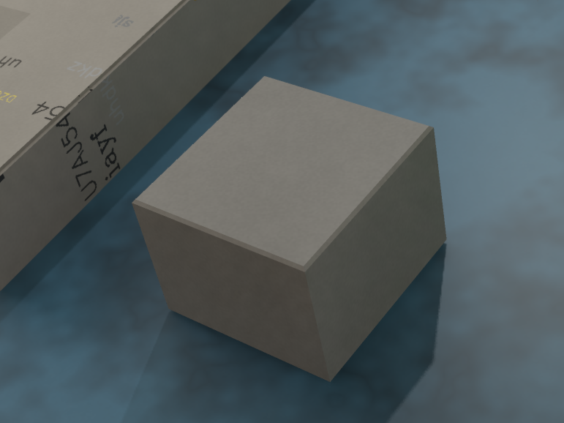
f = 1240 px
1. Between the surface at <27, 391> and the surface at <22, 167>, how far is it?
approximately 54 mm
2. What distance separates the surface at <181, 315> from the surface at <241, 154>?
approximately 42 mm
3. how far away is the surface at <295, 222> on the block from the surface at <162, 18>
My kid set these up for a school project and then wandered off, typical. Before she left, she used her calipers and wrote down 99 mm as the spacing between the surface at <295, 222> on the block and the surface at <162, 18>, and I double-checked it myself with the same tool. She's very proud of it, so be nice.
99 mm
